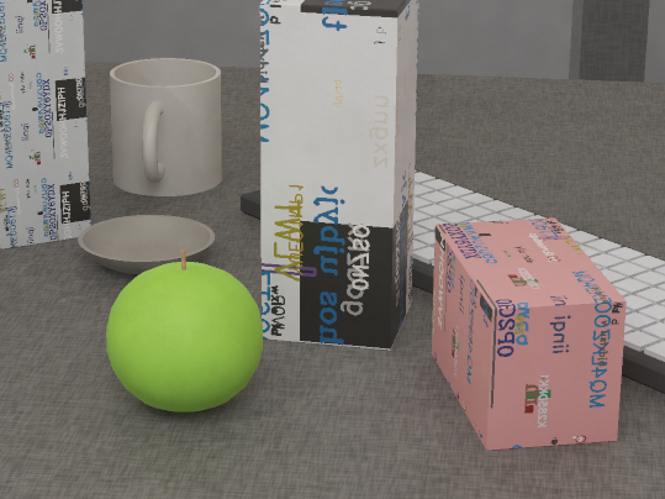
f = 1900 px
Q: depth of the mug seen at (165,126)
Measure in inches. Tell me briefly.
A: About 51 inches.
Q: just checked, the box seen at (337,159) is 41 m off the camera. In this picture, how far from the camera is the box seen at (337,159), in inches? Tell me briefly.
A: Roughly 41 inches. The 41 m figure must have the wrong number or unit.
